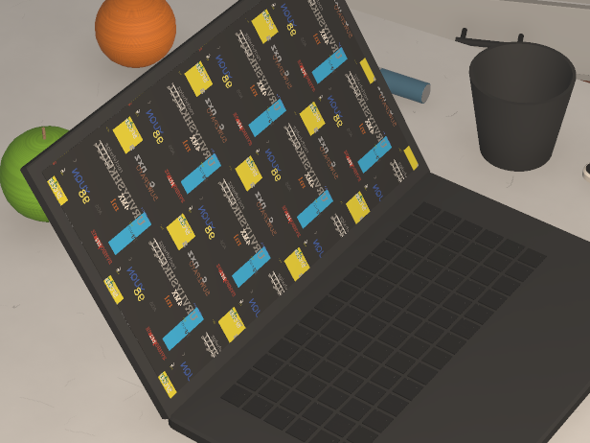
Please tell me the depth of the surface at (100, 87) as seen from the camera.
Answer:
about 6 feet
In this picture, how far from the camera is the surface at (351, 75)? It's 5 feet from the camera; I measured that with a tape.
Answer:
5 feet
